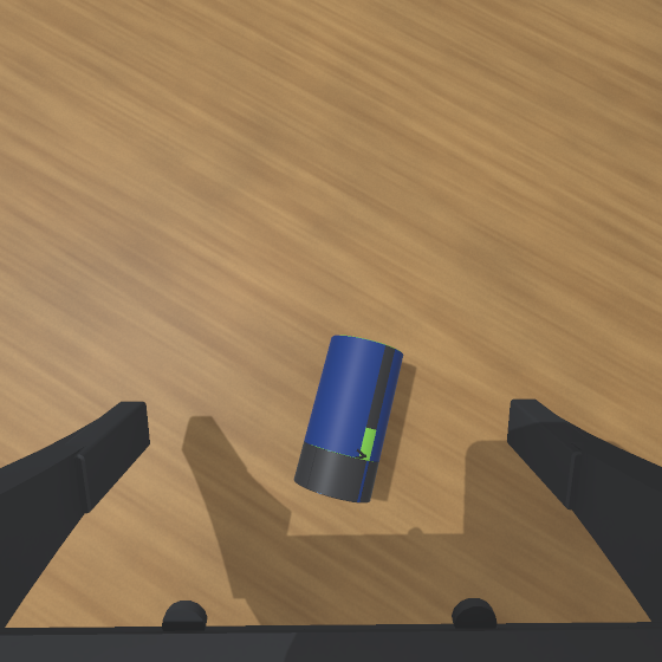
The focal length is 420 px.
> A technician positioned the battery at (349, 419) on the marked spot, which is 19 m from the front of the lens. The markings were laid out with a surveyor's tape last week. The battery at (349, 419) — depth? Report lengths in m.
I think there's been a mix-up: it looks like 0.129 m, not 19 m.
